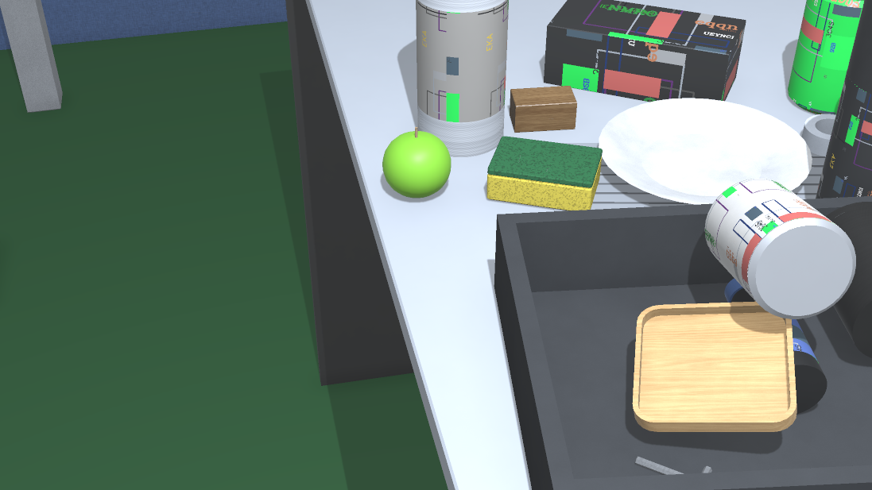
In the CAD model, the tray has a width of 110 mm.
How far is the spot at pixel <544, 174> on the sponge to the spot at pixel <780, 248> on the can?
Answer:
307 mm.
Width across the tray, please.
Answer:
110 mm.
